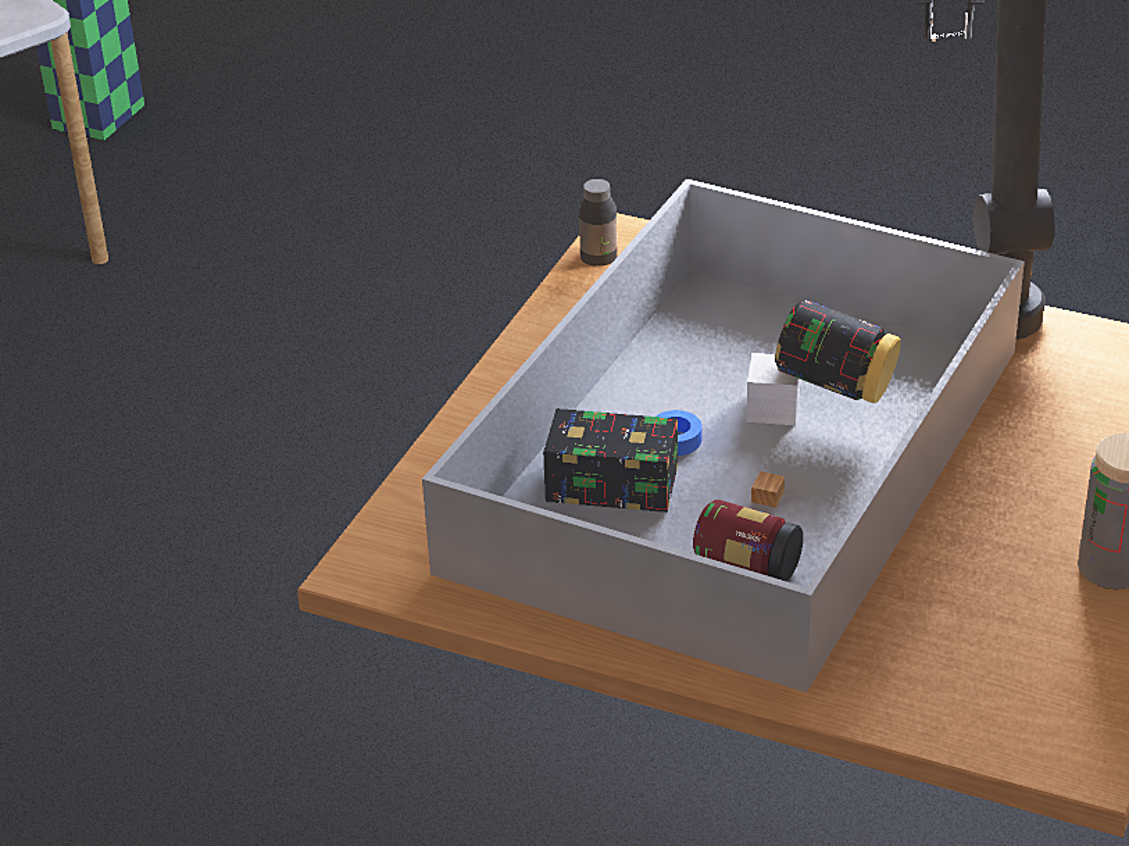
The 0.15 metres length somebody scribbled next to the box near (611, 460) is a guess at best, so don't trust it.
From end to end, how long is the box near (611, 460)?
0.13 metres
